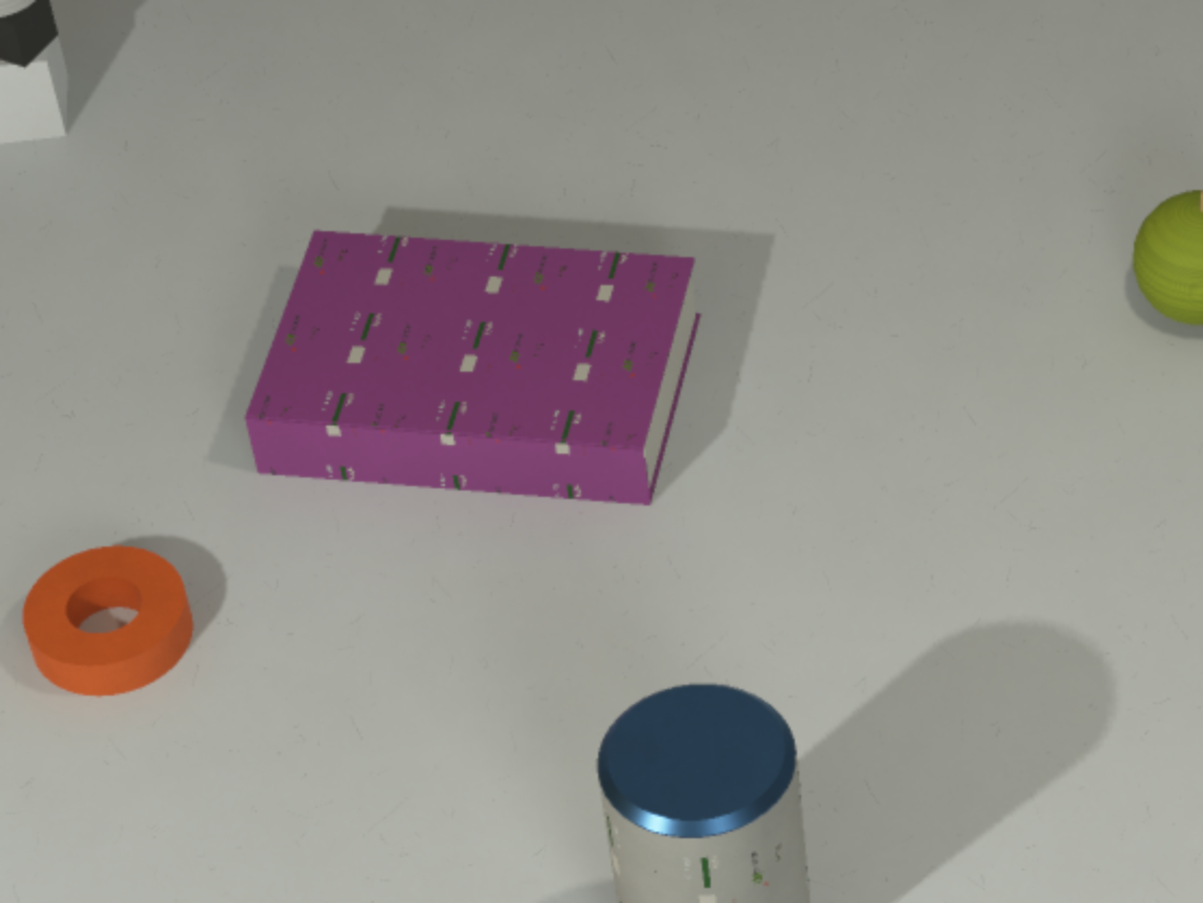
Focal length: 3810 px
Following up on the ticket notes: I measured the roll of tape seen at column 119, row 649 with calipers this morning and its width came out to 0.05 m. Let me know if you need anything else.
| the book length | 0.14 m |
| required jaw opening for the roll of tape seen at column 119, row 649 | 0.05 m |
